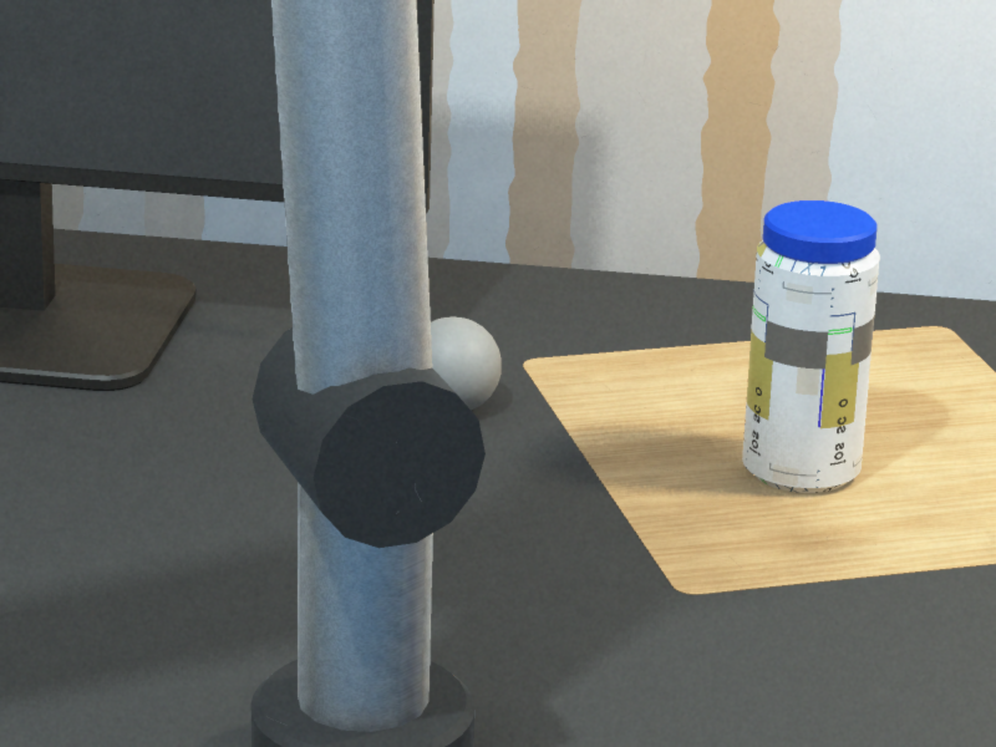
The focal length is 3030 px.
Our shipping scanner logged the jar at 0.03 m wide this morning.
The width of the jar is 0.03 m.
